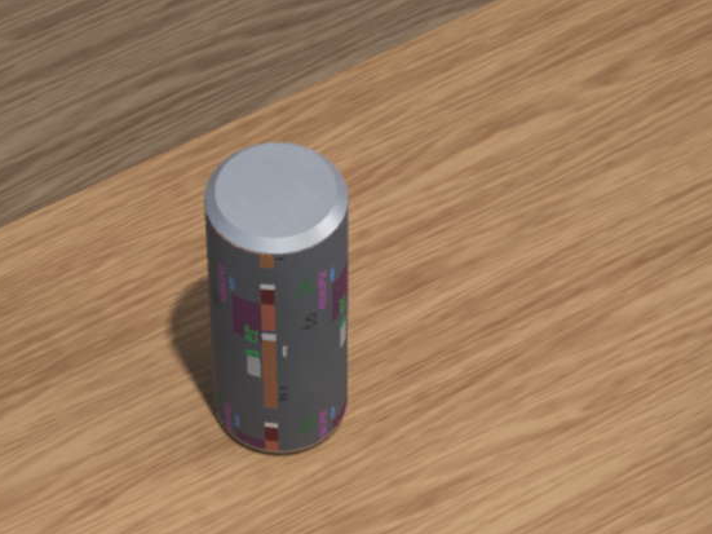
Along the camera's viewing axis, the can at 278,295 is 4.2 ft out.
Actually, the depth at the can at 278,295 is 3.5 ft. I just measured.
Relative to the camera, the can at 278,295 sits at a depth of 3.5 ft.
